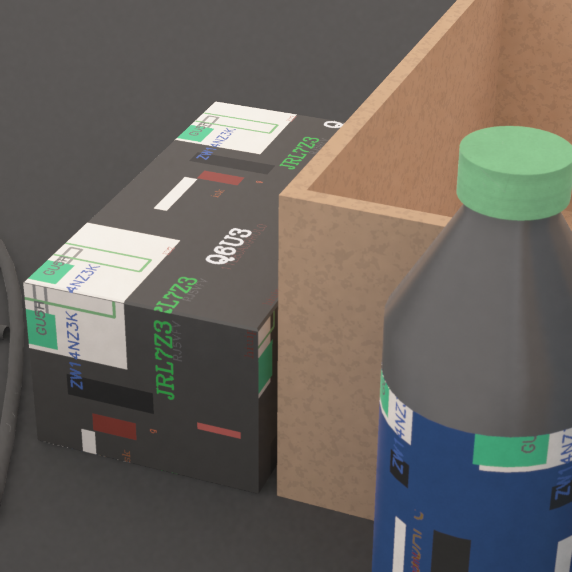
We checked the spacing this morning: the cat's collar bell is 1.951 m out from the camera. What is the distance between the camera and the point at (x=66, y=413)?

Approx. 0.558 m.

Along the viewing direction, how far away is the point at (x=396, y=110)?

Approx. 0.564 m.

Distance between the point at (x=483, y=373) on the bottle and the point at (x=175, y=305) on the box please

Approx. 0.155 m.

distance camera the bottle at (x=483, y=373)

Approx. 0.396 m.

